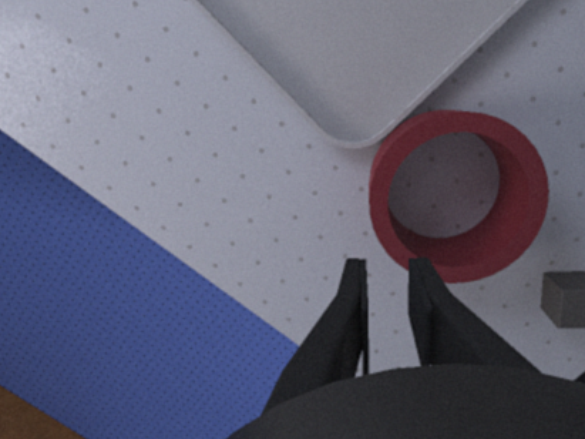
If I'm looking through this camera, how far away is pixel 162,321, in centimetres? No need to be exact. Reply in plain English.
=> The camera depth at pixel 162,321 is 120 centimeters.
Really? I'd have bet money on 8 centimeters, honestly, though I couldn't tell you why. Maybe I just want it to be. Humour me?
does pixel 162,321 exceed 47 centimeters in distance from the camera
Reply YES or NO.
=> YES
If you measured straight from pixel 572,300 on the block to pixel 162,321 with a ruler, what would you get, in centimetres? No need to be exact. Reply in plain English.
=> Taking depth into account, pixel 572,300 on the block and pixel 162,321 are 116 centimeters apart.
